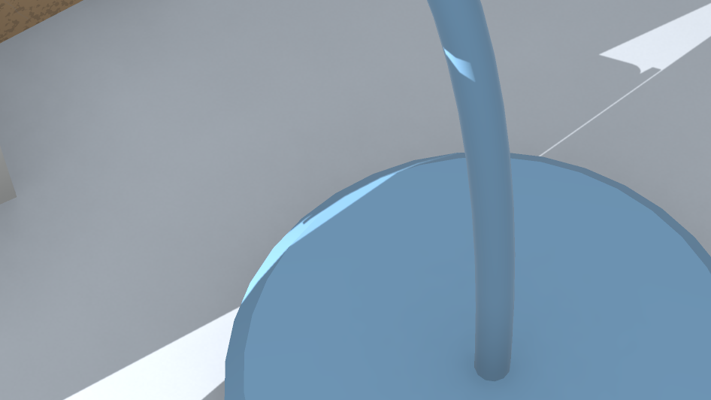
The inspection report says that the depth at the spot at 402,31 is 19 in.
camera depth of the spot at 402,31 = 19 in
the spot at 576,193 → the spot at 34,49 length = 5.8 in
